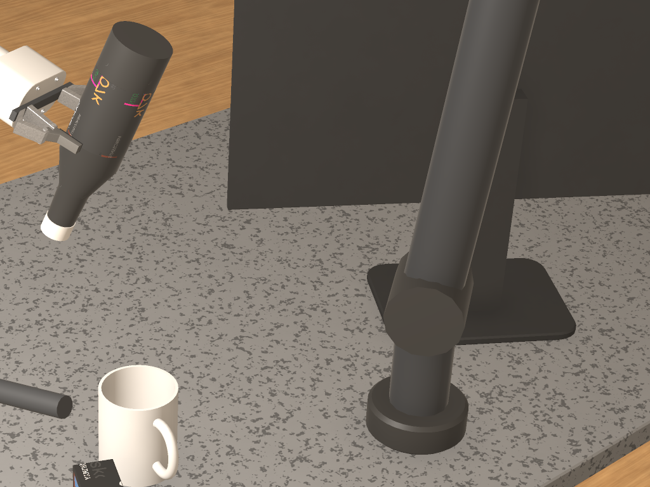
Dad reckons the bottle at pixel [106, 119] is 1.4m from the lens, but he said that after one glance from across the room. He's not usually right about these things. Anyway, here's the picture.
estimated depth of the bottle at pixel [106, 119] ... 1.58m
